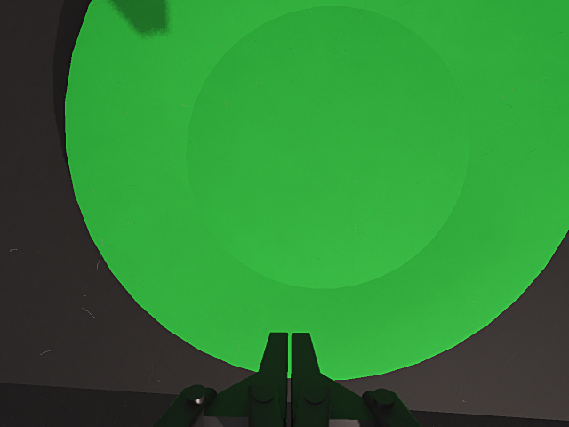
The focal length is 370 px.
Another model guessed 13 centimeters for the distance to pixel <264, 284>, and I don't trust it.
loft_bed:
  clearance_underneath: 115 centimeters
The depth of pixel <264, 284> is 22 centimeters.
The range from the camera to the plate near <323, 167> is 20 centimeters.
